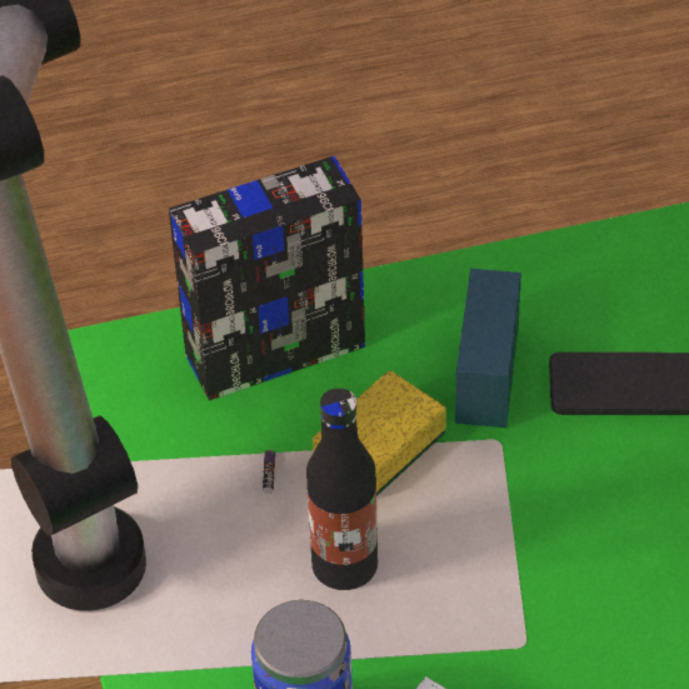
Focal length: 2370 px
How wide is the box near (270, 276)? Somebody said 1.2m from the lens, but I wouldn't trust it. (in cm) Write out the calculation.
Distance from the camera ≈ 220.8 cm
Edge pixels: (180, 306), (362, 249)
Size in pixels = sqrt((362 - 180)^2 + (306 - 249)^2) = 191 px
Actual size = distance from the camera * size in pixels / focal length = 220.8 * 191 / 2370 = 17.8 cm
